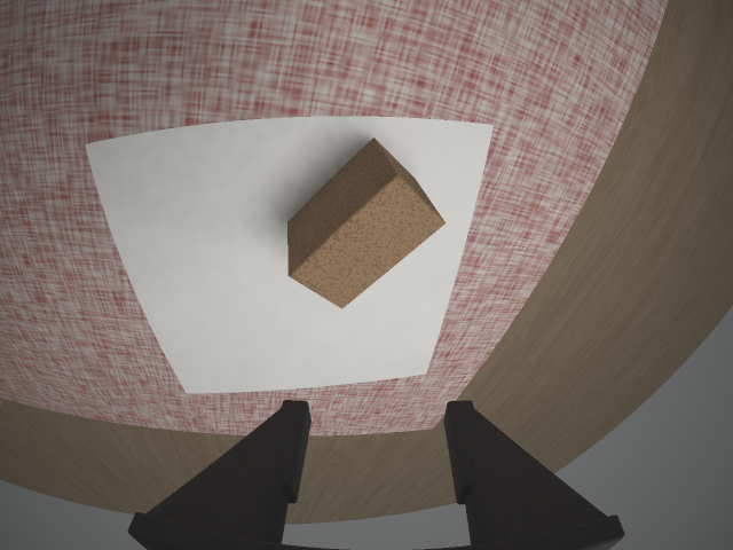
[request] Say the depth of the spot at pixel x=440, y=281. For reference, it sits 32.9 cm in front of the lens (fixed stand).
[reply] 32.9 cm
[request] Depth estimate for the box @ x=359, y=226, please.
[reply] 19.8 cm
